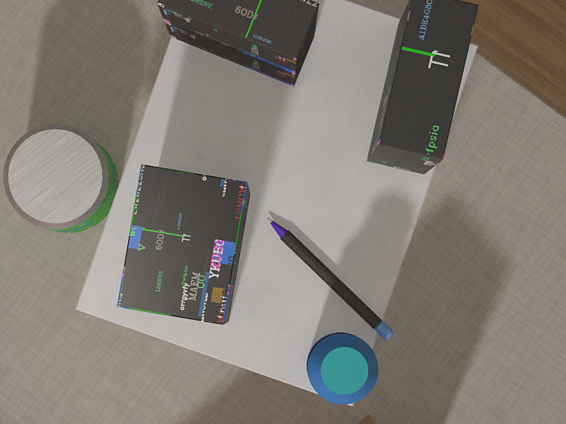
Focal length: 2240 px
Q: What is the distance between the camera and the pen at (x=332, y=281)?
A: About 1.5 meters.
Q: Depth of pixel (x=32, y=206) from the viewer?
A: Roughly 1.57 meters.
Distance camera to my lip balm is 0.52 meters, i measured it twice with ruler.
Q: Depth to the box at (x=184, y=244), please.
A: About 1.35 meters from the camera.
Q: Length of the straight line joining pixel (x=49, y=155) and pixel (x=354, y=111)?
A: roughly 0.22 meters
